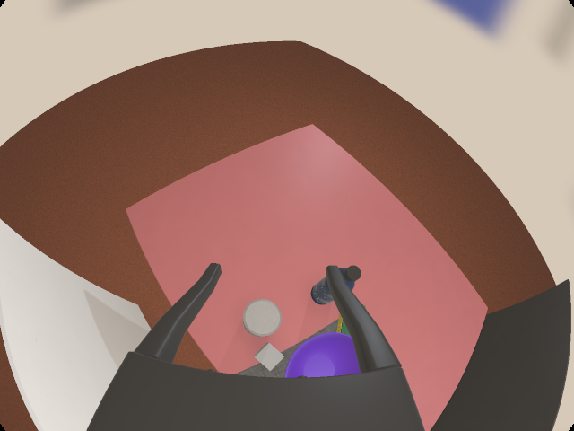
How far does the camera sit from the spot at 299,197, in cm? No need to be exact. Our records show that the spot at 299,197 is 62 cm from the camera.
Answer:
I'll go with the given 62 cm.
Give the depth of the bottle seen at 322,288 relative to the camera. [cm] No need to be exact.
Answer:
That's 41 cm.
